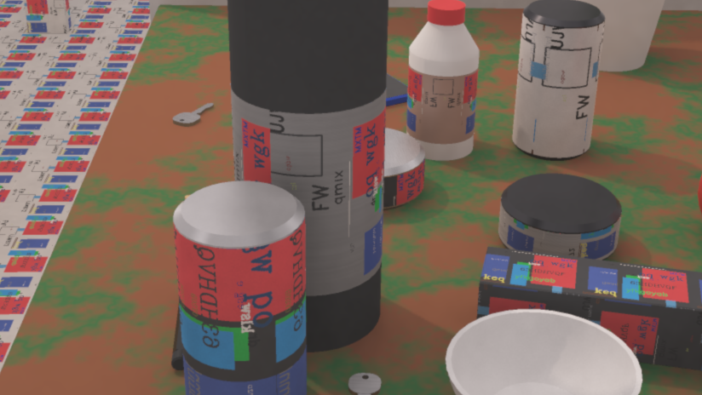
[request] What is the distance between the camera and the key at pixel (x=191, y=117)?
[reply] 935 mm.
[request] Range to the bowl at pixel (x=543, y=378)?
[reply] 608 mm.
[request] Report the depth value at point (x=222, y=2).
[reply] 1223 mm.
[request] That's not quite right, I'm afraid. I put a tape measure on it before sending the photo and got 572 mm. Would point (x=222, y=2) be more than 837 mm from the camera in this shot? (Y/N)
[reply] N.
